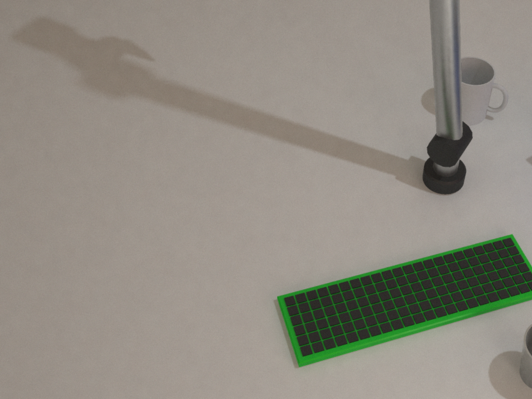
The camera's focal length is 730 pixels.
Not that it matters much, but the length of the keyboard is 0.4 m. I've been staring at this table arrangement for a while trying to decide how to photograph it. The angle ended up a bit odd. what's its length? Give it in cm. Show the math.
Physical size ≈ 40.0 cm (from the question)
So the length is 40.0 cm.
